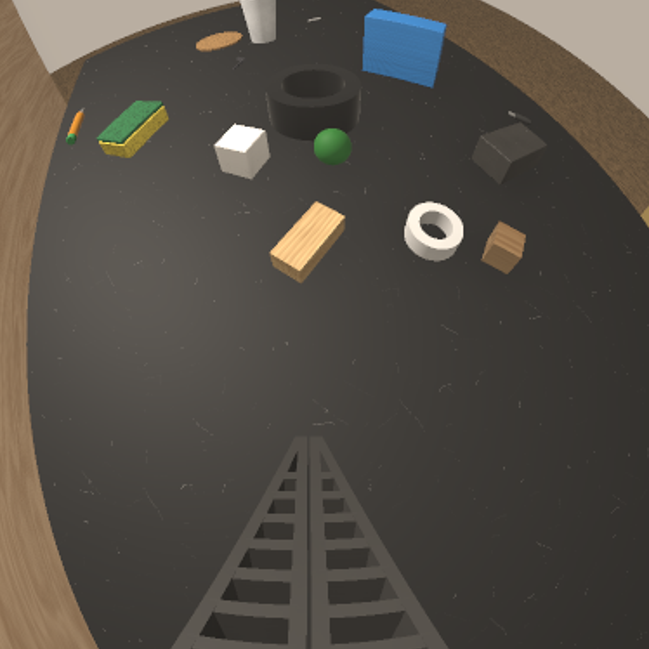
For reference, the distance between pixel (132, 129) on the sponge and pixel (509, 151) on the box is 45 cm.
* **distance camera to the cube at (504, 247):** 26.1 cm
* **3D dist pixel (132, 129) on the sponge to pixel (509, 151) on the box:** 45 cm
